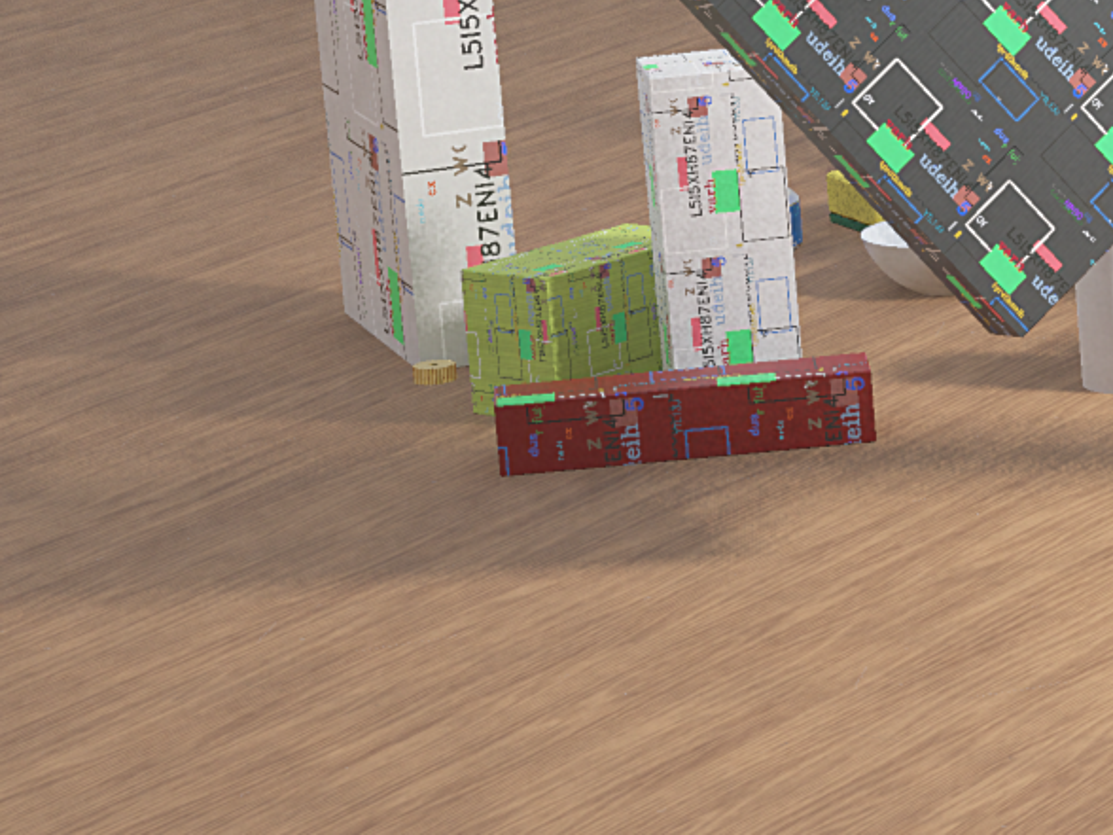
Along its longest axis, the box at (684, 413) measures 0.2 m.
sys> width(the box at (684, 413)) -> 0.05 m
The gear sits 3.6 m from the camera.
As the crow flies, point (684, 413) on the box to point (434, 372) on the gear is 0.3 m.
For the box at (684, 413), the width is 0.05 m.
